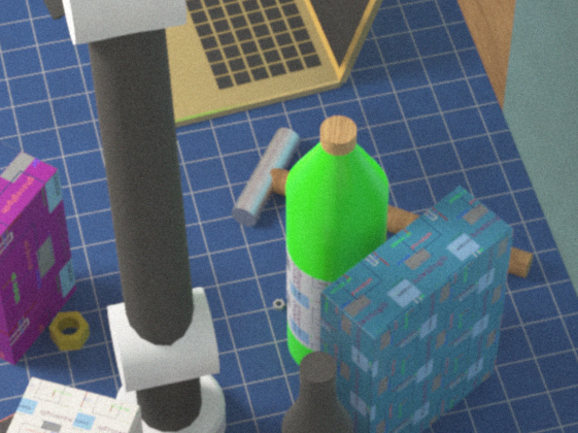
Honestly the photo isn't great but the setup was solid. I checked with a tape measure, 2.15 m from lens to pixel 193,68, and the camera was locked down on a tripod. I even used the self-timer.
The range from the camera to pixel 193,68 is 2.15 m.
